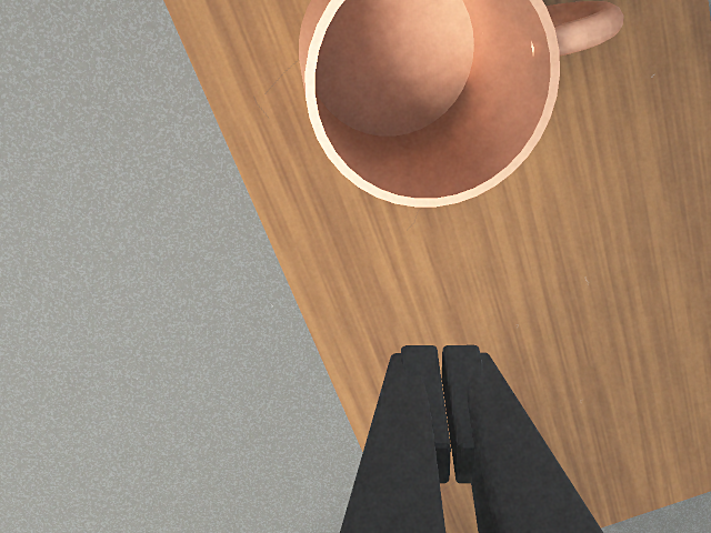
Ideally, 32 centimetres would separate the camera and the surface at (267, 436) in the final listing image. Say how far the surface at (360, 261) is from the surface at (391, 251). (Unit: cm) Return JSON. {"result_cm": 1.6}
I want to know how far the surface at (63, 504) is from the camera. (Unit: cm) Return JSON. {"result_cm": 37.5}
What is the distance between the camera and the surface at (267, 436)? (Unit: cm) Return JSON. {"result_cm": 37.1}
